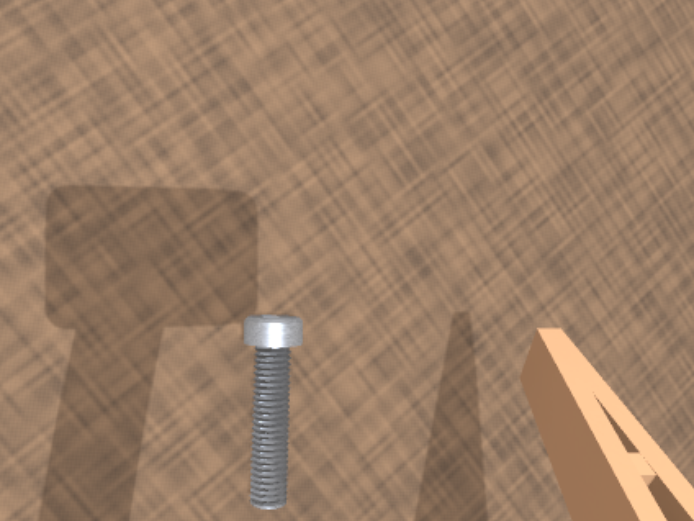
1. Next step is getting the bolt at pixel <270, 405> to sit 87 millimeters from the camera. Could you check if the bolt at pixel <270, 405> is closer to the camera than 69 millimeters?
No.
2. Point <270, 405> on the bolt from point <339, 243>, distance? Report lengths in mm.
Roughly 39 millimeters.
